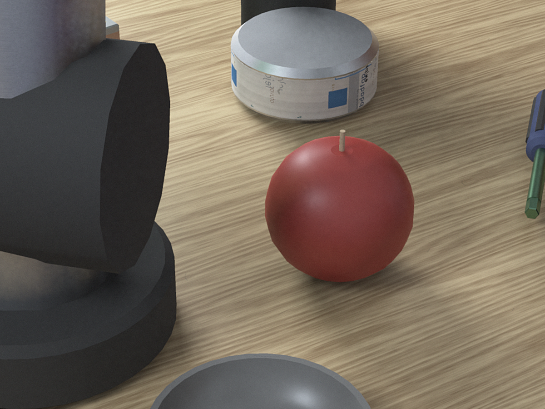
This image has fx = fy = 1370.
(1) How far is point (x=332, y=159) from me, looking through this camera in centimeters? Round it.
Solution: 62
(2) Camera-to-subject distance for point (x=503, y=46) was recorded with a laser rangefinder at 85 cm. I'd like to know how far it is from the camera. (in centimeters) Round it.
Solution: 85
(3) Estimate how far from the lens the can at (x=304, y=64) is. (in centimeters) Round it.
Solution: 76
